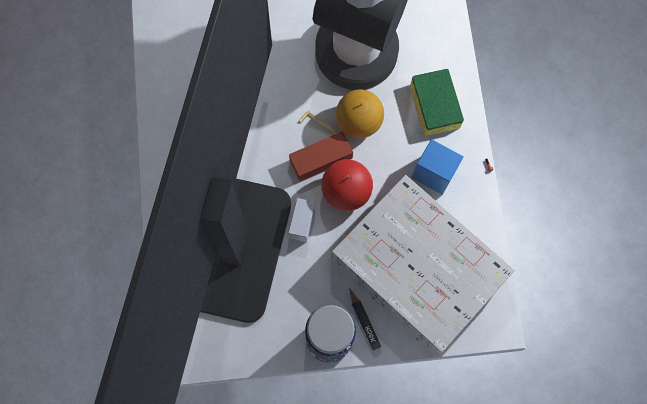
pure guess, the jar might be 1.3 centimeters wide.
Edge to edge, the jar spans 6.8 centimeters.
